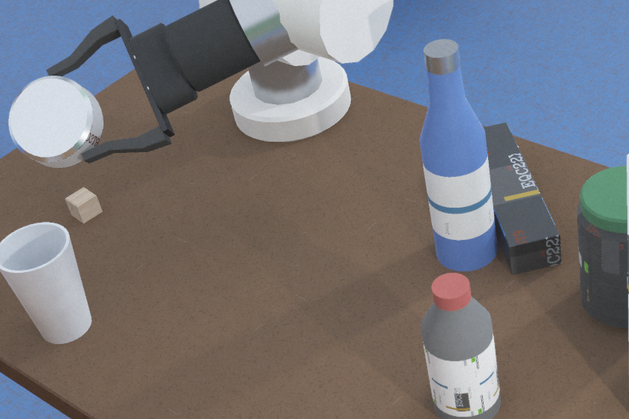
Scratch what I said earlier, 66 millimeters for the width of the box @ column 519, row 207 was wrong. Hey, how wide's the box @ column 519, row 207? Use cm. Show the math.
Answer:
Distance from the camera ≈ 114.9 cm
Edge pixels: (493, 207), (538, 189)
Apparent size = √((538 − 493)² + (207 − 189)²) = 48 px
Focal length ≈ 1180 px
Real size = distance from the camera × apparent size / focal length = 114.9 × 48 / 1180 = 4.7 cm
